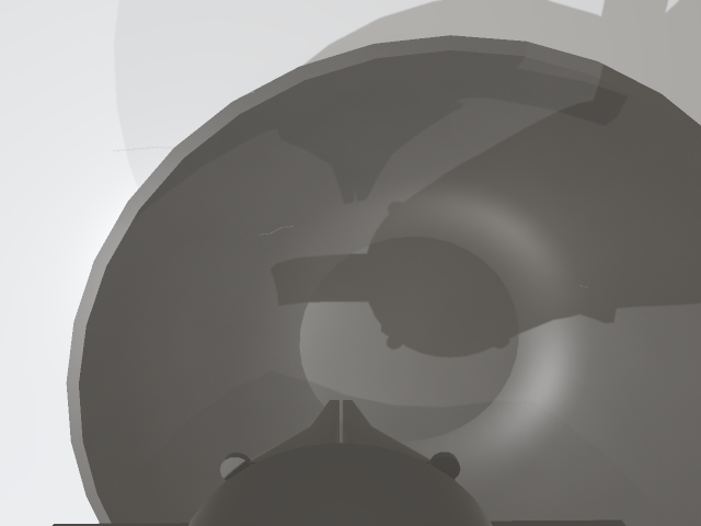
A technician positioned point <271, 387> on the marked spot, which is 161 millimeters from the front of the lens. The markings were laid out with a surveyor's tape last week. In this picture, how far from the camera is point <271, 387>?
161 millimeters
